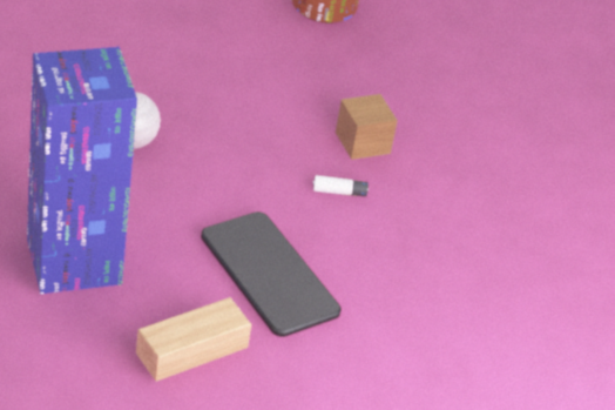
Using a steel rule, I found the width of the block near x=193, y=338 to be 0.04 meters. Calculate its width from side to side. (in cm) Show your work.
Physical size ≈ 4.0 cm (your figure)
There's nothing to calculate: the width is 4.0 cm.
